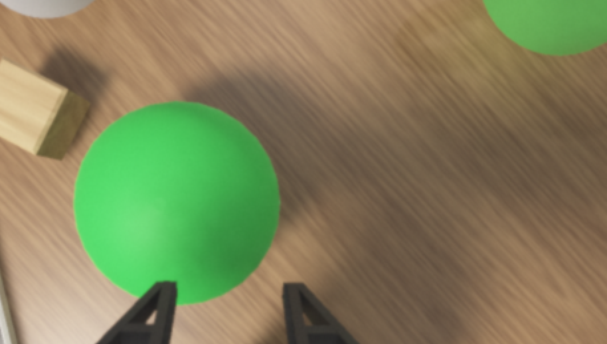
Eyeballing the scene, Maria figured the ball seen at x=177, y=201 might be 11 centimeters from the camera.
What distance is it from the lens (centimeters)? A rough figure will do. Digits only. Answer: 14
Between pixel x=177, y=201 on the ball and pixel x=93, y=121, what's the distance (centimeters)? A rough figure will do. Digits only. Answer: 10
